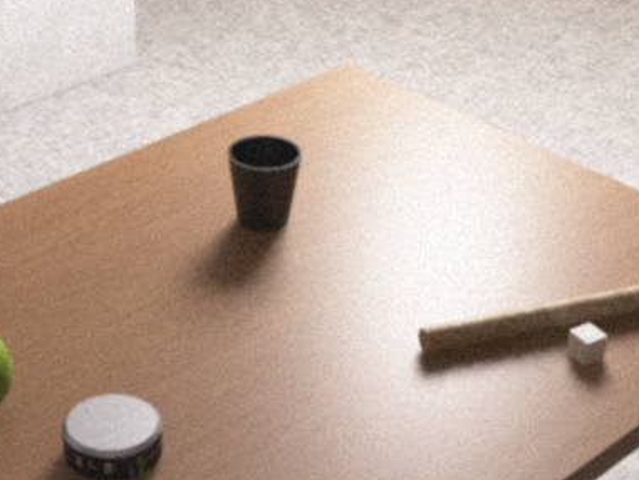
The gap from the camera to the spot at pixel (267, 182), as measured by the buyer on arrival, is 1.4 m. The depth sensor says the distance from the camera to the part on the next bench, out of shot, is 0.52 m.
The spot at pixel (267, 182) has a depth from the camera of 1.4 m.
